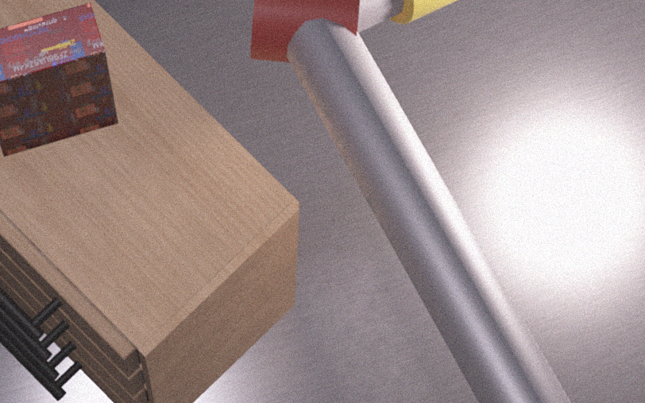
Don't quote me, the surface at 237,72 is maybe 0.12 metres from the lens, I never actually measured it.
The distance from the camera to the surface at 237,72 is 2.62 metres.
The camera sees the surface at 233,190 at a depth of 2.23 metres.
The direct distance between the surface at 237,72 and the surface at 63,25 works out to 0.57 metres.
